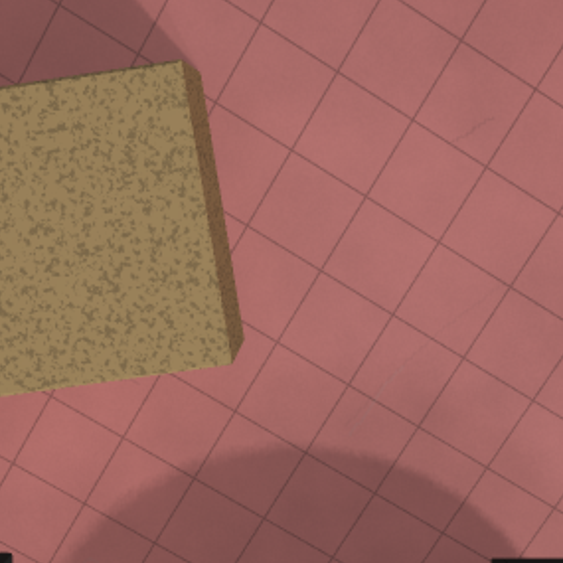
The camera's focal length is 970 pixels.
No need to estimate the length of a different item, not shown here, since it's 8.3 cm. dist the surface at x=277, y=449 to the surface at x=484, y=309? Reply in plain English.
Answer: About 7.2 cm, straight-line.
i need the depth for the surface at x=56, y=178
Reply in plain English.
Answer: Roughly 23.6 cm.
